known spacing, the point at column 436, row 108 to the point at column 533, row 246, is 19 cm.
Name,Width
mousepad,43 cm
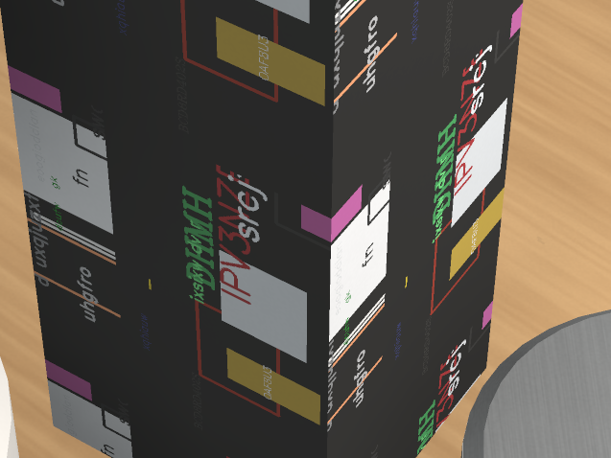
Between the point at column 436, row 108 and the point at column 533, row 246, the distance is 19 cm.
